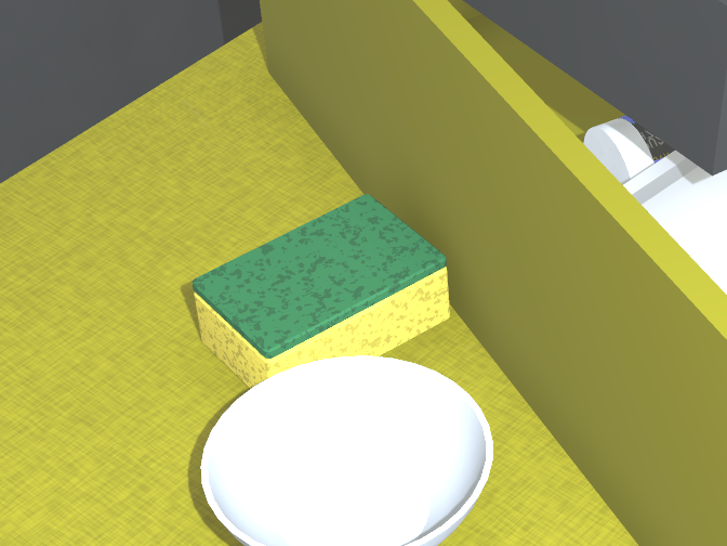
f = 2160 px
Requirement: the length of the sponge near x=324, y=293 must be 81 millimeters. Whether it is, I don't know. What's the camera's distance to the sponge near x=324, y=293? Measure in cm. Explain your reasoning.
Actual span ~ 11.6 cm
Opposite edges: (215, 352), (432, 245)
Span in the image = sqrt((432 - 215)**2 + (352 - 245)**2) = 242 px
Distance = focal length * actual span / span in the image = 2160 * 11.6 / 242 = 103.5 cm
